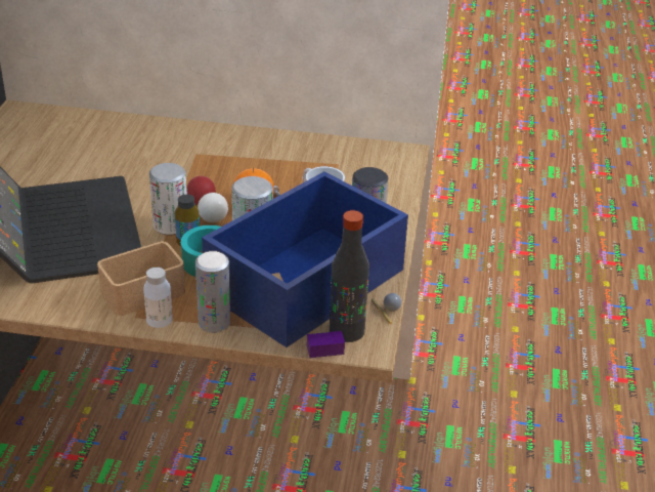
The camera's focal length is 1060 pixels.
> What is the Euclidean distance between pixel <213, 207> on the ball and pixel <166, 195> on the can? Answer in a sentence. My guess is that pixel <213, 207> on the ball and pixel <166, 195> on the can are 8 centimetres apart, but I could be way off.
That's roughly 10 centimetres.
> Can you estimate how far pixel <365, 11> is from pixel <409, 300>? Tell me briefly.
Around 73 centimetres, point to point.
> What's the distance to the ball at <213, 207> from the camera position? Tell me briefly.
Around 197 centimetres.
